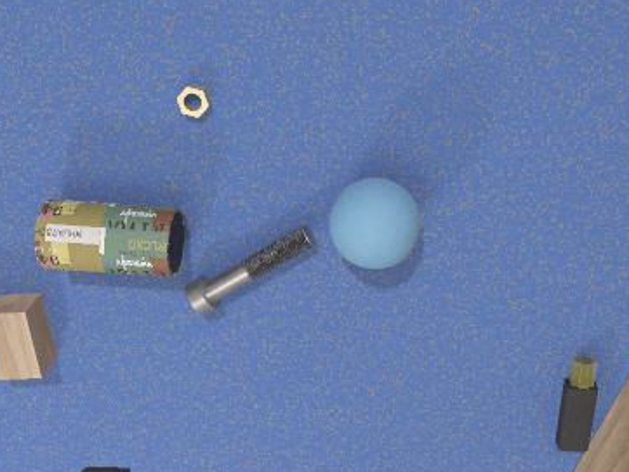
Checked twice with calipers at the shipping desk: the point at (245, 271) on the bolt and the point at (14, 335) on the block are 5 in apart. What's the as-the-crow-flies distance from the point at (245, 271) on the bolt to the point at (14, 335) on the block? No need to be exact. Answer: 5 in
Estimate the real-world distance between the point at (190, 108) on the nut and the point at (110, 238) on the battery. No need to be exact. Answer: 3 in
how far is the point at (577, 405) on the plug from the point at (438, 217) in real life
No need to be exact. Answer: 5 in
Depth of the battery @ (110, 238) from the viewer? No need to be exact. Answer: 16 in
